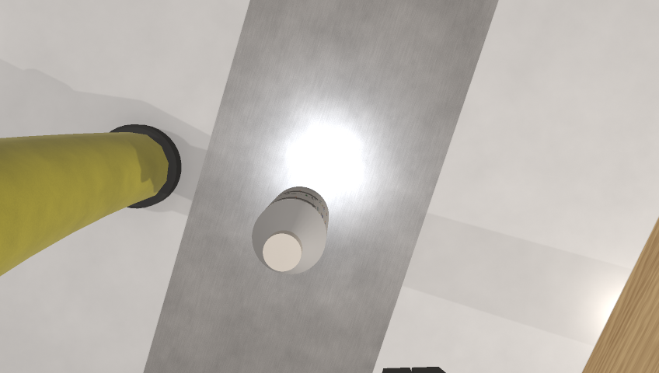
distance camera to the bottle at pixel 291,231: 0.43 meters
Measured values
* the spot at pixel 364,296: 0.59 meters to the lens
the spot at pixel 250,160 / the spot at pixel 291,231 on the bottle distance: 0.17 meters
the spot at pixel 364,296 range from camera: 0.59 meters
